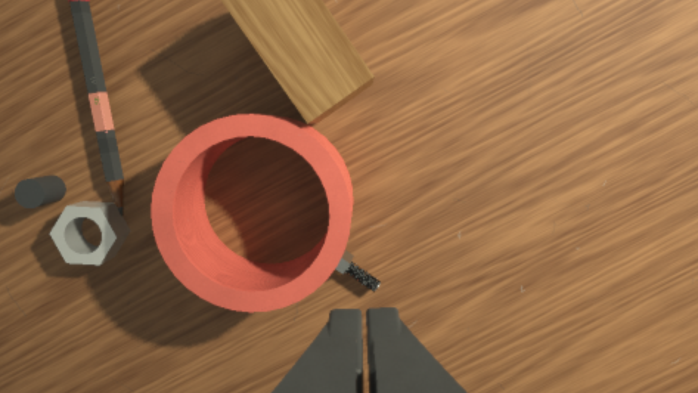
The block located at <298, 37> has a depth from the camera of 0.225 m.
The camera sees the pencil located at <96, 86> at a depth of 0.273 m.
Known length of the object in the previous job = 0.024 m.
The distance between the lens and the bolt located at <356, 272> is 0.285 m.
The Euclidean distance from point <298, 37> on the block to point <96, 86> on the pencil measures 0.125 m.
